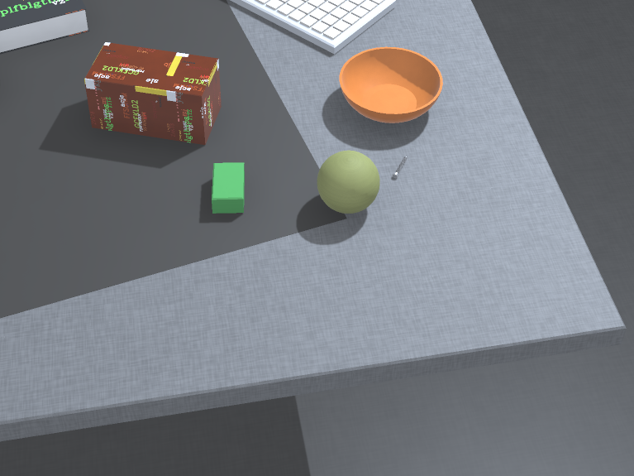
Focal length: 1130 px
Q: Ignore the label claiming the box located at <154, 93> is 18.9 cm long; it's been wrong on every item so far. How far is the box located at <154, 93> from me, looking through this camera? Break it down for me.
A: Actual size ~ 15.5 cm
Opposite edges: (85, 83), (221, 103)
Size in pixels = sqrt((221 - 85)**2 + (103 - 83)**2) = 137 px
Distance from the camera = focal length * actual size / size in pixels = 1130 * 15.5 / 137 = 127.8 cm
